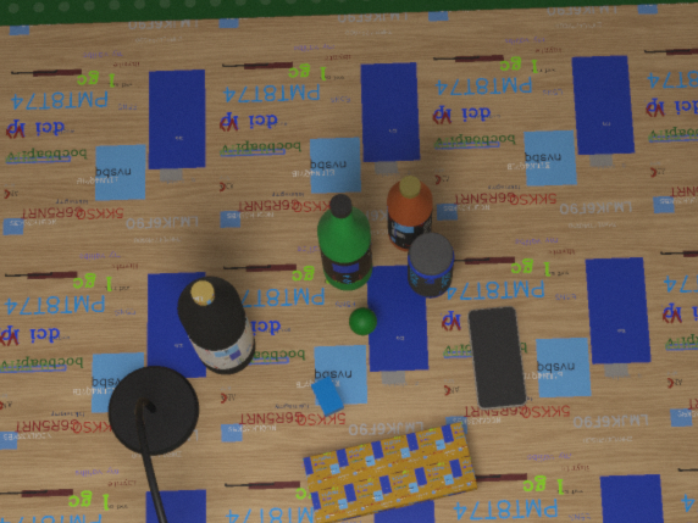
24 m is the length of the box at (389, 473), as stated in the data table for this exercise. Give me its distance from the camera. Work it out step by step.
24 m can't be right, so I'll go by the picture.
Physical size ≈ 23.8 cm
Endpoints: (310, 492), (468, 455)
Size in the image = √((468 − 310)² + (492 − 455)²) = 162 px
Focal length ≈ 1630 px
Distance = focal length × physical size ÷ size in the image = 1630 × 23.8 ÷ 162 = 239.5 cm
